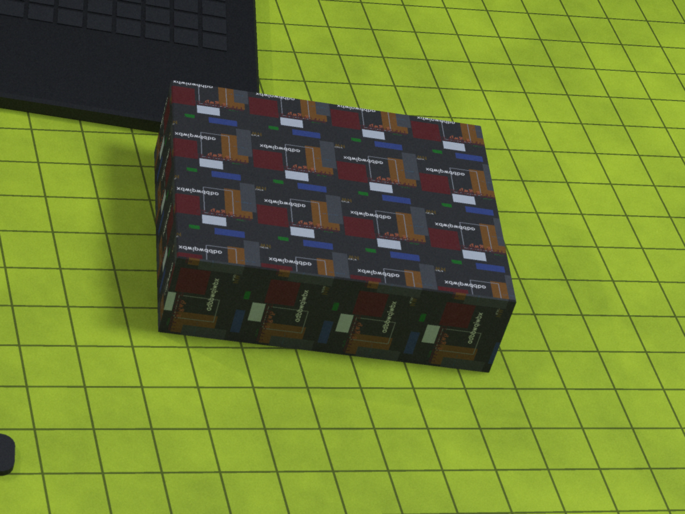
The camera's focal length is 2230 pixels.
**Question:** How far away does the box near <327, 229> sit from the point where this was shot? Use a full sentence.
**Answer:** Along the camera's viewing axis, the box near <327, 229> is 126.6 cm out.

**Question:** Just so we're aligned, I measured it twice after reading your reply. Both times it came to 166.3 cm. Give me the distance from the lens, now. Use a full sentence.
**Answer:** The distance between the lens and the box near <327, 229> is 166.3 cm.

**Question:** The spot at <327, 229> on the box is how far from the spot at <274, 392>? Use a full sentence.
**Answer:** As the crow flies, the spot at <327, 229> on the box to the spot at <274, 392> is 13 cm.

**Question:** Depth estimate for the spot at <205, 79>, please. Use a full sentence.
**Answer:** The camera depth at the spot at <205, 79> is 187.2 cm.

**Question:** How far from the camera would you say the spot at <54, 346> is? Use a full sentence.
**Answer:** The range from the camera to the spot at <54, 346> is 160.8 cm.

